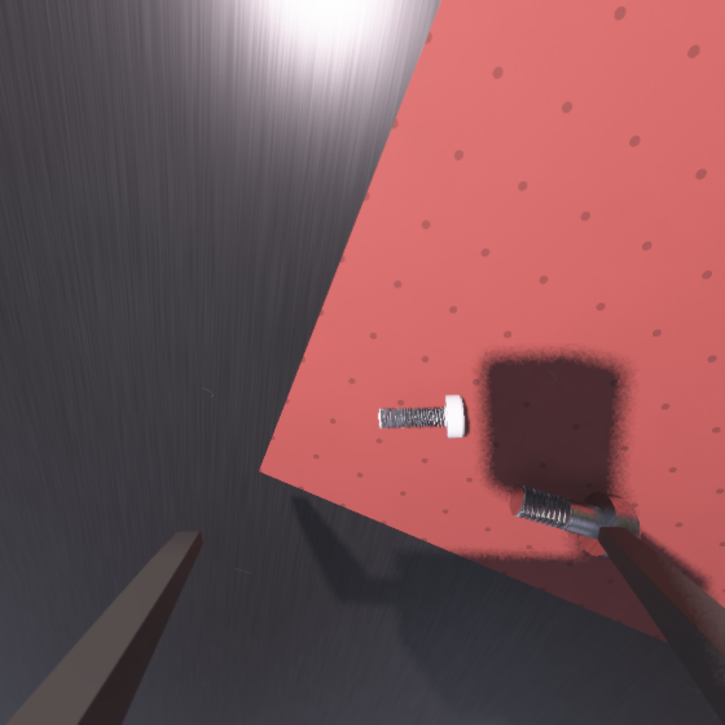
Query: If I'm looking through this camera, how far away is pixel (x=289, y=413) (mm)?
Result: The camera is 156 millimeters from pixel (x=289, y=413).
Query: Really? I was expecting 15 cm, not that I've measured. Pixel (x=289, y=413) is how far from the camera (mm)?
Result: Around 156 millimeters.
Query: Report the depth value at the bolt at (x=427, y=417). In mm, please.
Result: Approximately 136 millimeters.
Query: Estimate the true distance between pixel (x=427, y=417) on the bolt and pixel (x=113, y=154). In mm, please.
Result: The distance is about 134 millimeters.
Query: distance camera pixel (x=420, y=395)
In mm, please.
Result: 144 millimeters.
